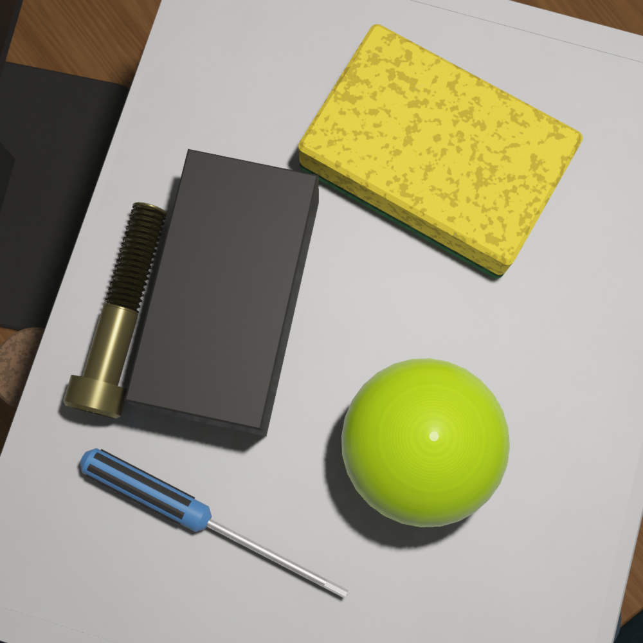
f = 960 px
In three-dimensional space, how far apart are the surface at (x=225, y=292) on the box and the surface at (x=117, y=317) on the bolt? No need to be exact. 5 centimetres.
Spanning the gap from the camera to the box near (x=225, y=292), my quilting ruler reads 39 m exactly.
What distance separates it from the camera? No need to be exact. Roughly 39 centimetres. The 39 m figure must have the wrong number or unit.
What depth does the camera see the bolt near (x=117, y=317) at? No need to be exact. 41 centimetres.
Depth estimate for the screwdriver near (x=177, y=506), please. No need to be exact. 40 centimetres.
